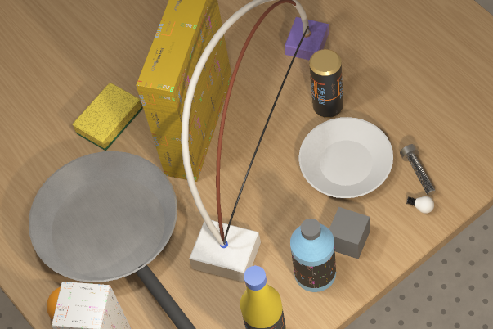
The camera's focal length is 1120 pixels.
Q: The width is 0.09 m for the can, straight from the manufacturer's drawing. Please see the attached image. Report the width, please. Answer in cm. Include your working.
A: Physical span = 9.0 cm (your figure)
No estimate is needed, so the answer is 9.0 cm.
